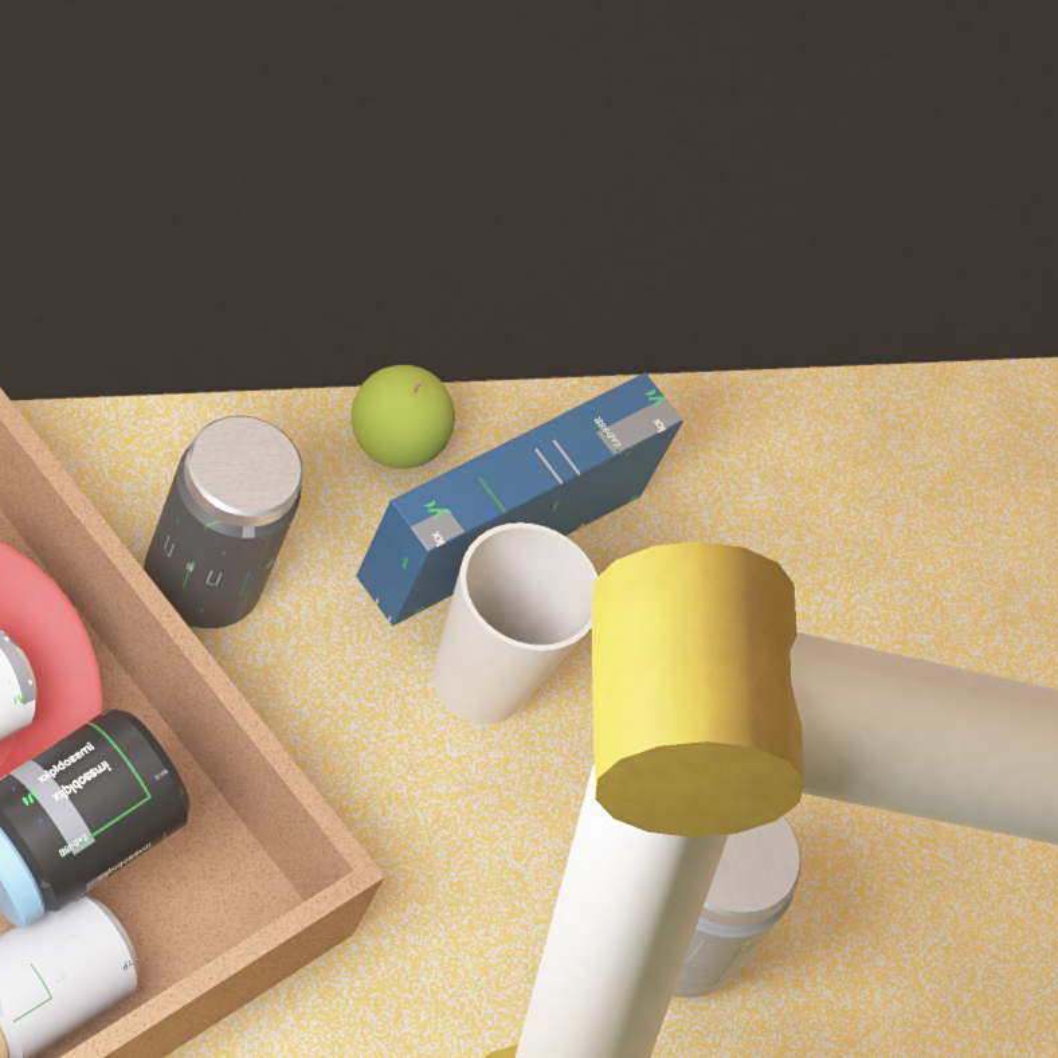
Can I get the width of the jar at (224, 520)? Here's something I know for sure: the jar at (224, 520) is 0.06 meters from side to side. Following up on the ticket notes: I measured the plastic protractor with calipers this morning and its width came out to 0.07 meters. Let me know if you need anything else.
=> 0.06 meters.
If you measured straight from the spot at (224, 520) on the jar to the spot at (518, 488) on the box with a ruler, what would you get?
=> Around 0.16 meters.
